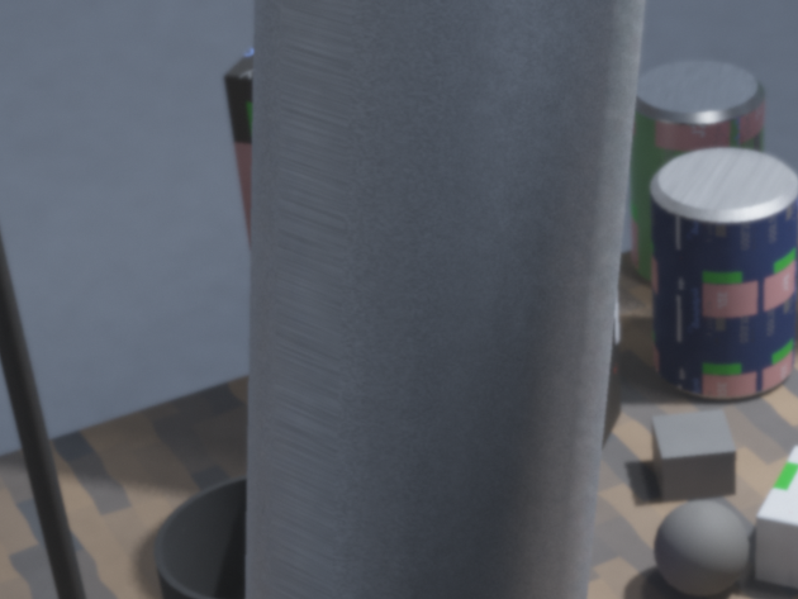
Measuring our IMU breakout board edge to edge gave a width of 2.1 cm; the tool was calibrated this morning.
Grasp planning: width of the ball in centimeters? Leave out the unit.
4.1
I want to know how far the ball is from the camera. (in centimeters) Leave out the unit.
89.3
